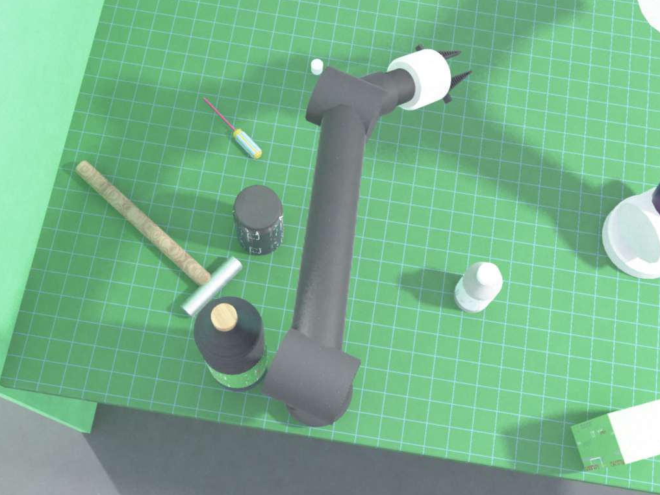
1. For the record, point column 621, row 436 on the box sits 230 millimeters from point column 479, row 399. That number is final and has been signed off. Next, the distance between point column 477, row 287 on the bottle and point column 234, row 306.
around 382 millimeters
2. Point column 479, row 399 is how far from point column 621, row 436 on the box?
230 millimeters
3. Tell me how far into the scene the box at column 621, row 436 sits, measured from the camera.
around 1135 millimeters
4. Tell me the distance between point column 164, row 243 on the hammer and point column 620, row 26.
around 866 millimeters
